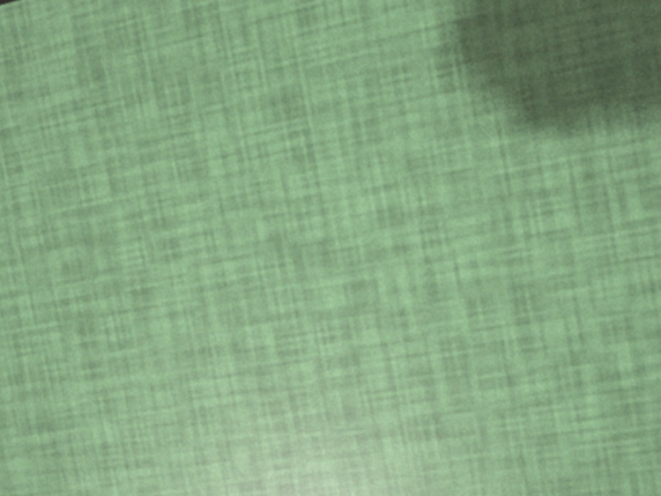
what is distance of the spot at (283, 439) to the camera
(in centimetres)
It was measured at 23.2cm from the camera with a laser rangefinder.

23.2

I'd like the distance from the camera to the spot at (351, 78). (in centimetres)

22.2

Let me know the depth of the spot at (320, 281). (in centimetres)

22.7

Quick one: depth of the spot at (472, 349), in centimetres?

21.7

